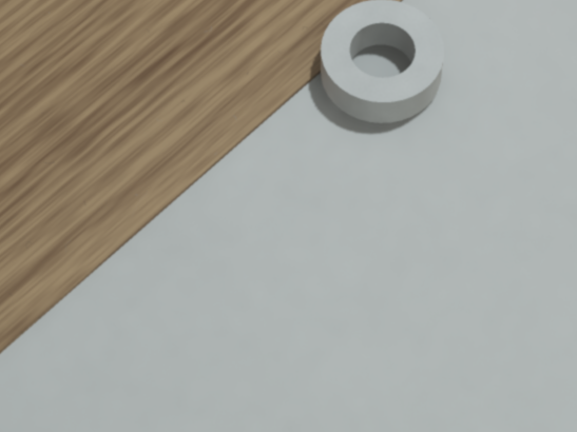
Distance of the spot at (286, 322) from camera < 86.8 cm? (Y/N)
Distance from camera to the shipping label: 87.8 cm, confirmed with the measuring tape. Y
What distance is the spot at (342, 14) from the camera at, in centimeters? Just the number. 79.1
